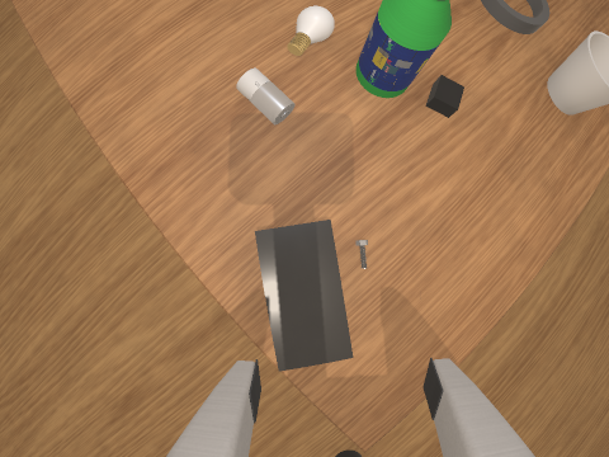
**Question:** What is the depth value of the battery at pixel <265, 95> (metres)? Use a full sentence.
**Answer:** The depth of the battery at pixel <265, 95> is 0.3 m.

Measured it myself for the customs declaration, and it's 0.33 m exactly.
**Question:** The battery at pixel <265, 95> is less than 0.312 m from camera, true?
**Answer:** no

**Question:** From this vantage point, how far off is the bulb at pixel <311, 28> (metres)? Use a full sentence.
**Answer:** The camera sees the bulb at pixel <311, 28> at a depth of 0.336 m.

